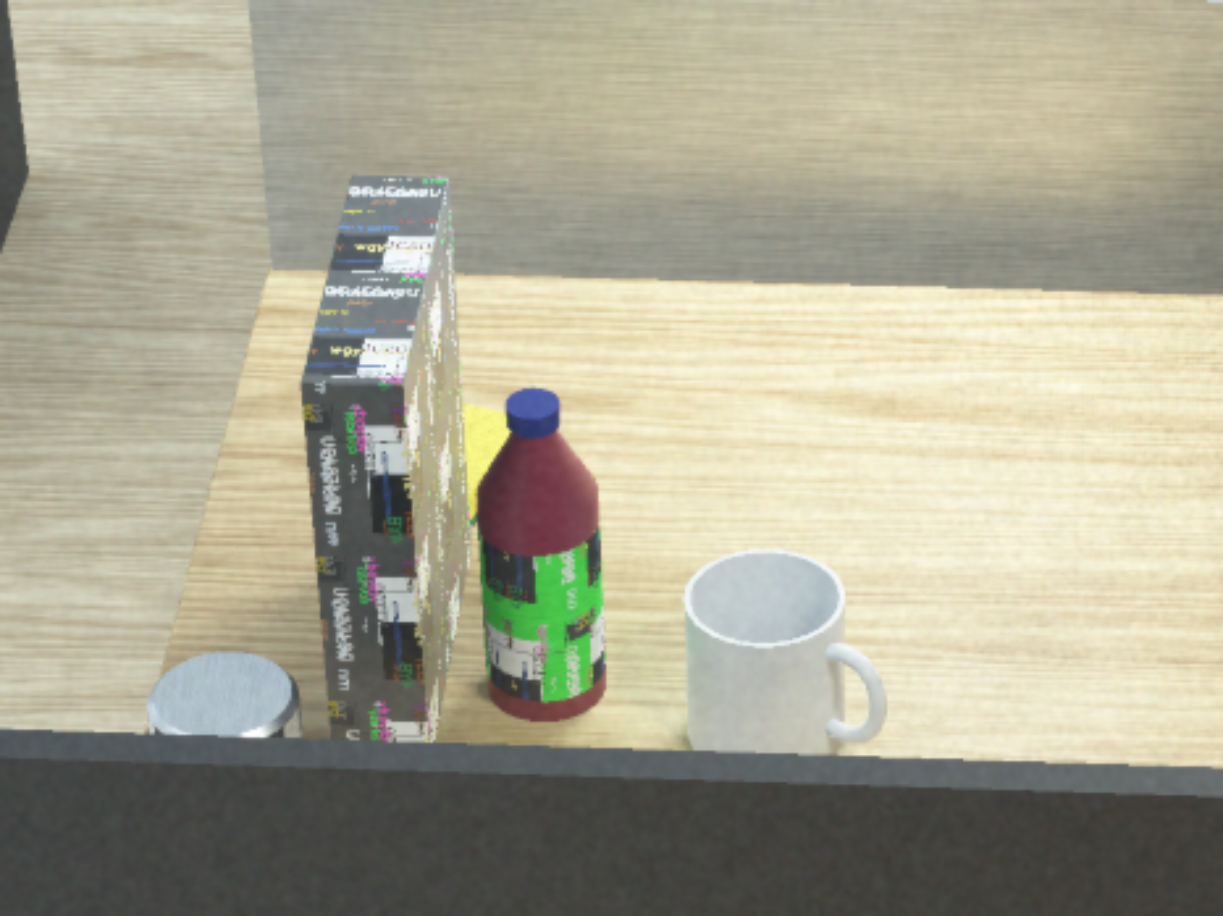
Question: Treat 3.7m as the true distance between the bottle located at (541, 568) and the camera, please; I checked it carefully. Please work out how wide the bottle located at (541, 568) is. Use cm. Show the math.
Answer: Depth = 370.0 cm, as given
Endpoints: (482, 558), (600, 551)
Apparent span = √((600 - 482)² + (558 - 551)²) = 118 px
Focal length ≈ 4900 px
Physical span = depth × apparent span / focal length = 370.0 × 118 / 4900 = 8.9 cm
